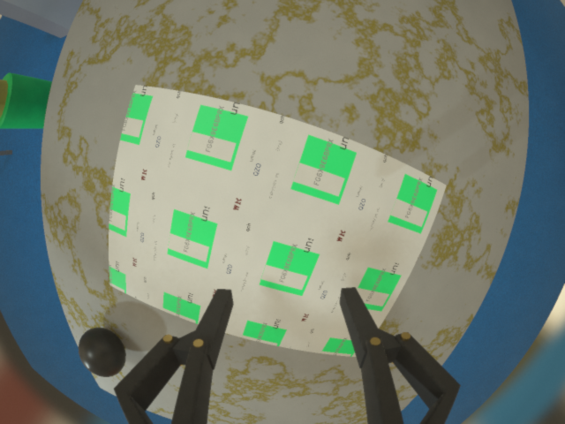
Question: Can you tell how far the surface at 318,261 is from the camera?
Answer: The distance from the camera to the surface at 318,261 is 18.7 cm.

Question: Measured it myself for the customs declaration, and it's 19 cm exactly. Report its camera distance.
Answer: The range from the camera to the surface at 318,261 is 19 cm.

